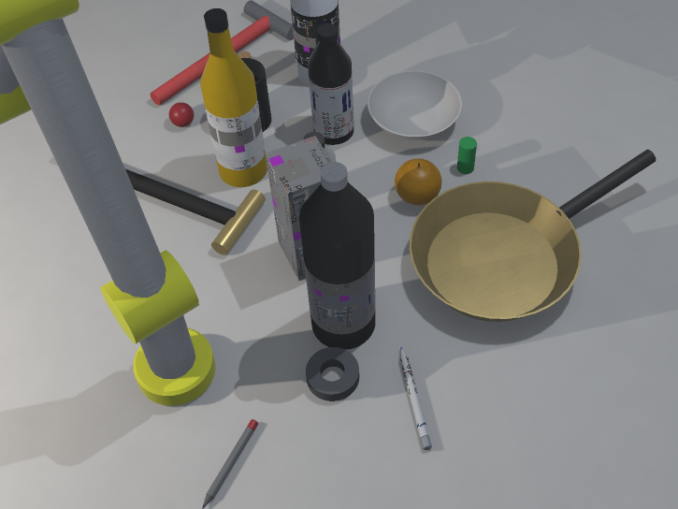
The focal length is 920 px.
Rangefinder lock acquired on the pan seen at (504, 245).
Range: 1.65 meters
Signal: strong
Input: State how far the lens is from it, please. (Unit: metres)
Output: According to the information above, 1.65 meters.
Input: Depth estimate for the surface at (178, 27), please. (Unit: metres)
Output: 2.05 meters.
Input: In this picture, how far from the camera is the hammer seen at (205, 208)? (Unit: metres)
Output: Depth: 1.7 meters.
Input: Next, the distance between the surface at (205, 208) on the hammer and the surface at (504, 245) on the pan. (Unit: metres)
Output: Straight line: 0.55 meters.
